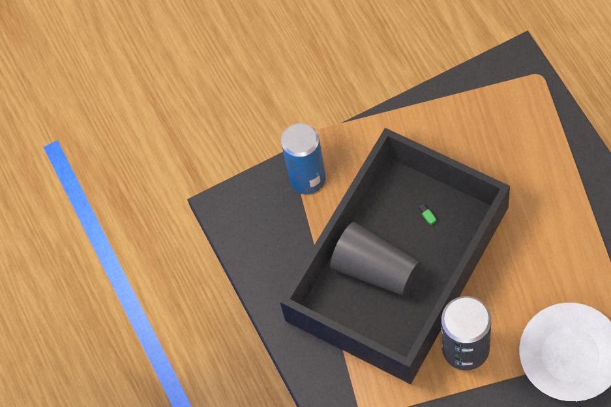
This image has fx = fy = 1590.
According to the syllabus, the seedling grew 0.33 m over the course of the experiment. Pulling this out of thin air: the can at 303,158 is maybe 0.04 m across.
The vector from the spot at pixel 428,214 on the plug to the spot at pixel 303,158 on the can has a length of 0.21 m.
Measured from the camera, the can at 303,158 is 2.2 m away.
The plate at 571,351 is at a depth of 2.19 m.
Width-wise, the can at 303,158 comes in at 0.05 m.
